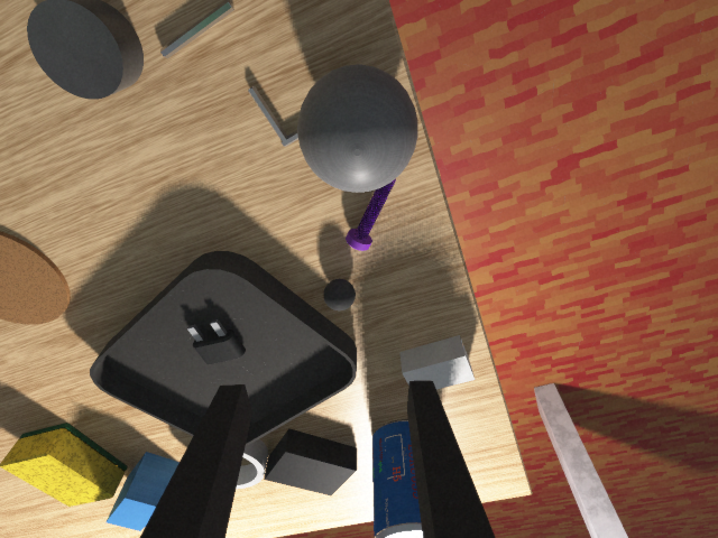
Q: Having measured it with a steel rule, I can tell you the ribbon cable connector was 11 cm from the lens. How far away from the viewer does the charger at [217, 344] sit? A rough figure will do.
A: 34 cm.
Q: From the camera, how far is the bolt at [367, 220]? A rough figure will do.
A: 28 cm.
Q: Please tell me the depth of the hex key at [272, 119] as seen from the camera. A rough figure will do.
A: 25 cm.
